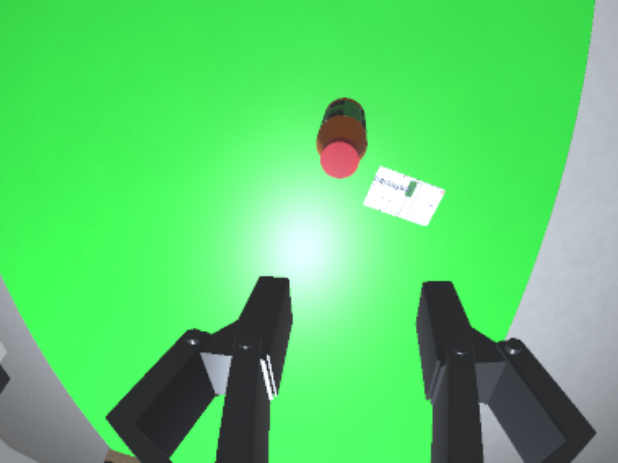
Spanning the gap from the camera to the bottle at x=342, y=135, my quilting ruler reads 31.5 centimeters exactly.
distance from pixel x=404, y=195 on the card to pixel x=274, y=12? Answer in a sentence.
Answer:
A straight line from pixel x=404, y=195 on the card to pixel x=274, y=12 would be 27.2 centimeters long.
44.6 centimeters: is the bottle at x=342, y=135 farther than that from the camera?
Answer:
No.
